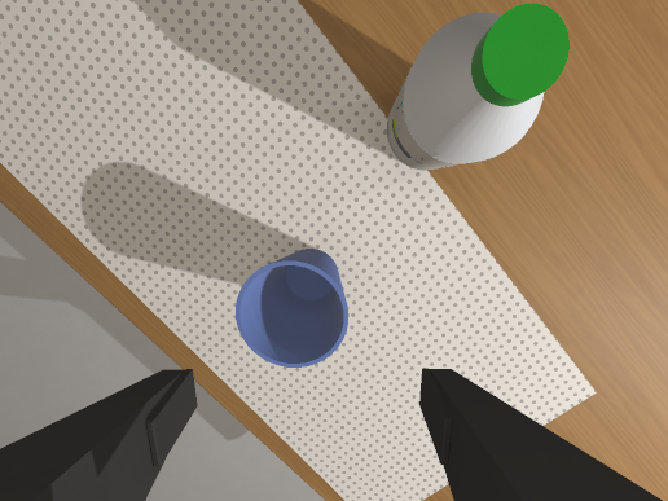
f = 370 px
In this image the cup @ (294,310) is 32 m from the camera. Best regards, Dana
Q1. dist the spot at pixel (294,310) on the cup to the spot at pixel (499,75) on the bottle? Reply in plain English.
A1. 23.3 centimeters or so.

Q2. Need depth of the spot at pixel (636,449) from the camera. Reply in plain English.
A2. I'd estimate 35.5 centimeters.

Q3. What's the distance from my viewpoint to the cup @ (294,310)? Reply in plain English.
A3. That 32 m doesn't fit this picture. I'd estimate 31.7 centimeters.

